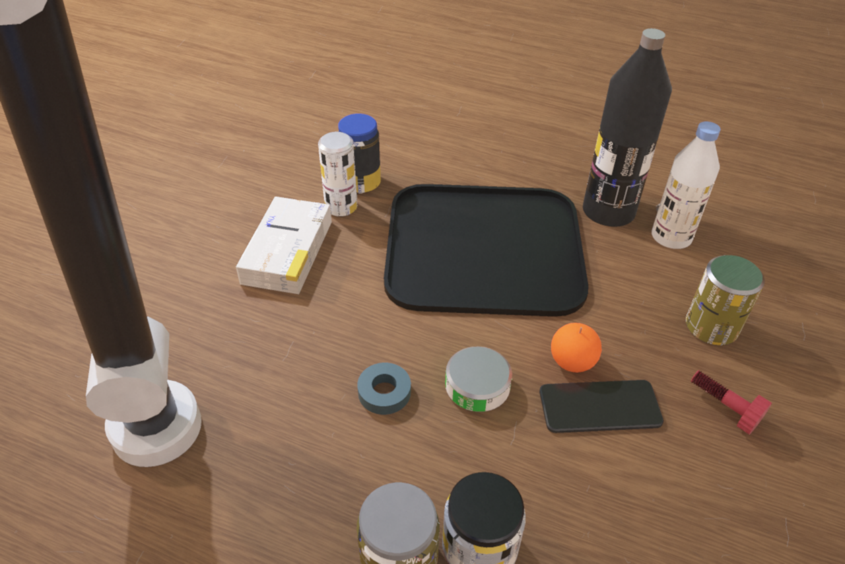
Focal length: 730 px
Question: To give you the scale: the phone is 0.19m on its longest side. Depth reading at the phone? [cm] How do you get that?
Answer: Real span = 19.0 cm, as given
Edges: (543, 408), (657, 403)
Apparent span = sqrt((657 - 543)^2 + (408 - 403)^2) = 114 px
Distance = focal length * real span / apparent span = 730 * 19.0 / 114 = 121.7 cm
